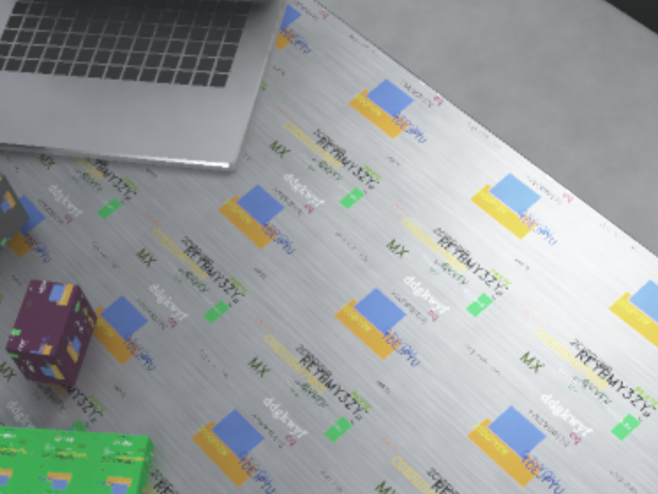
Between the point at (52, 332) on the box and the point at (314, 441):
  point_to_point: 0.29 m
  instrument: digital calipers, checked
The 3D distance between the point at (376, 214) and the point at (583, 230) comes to 0.22 m.
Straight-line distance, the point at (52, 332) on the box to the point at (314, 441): 0.29 m.
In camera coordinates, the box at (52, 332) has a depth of 1.56 m.
